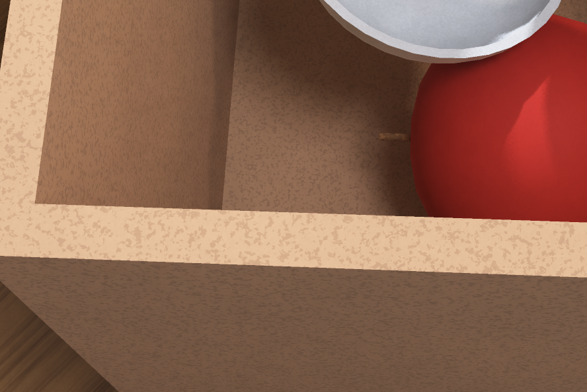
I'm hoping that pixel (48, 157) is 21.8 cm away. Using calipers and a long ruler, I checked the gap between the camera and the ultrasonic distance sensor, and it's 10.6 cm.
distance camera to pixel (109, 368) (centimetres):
31.7
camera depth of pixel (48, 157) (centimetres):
23.7
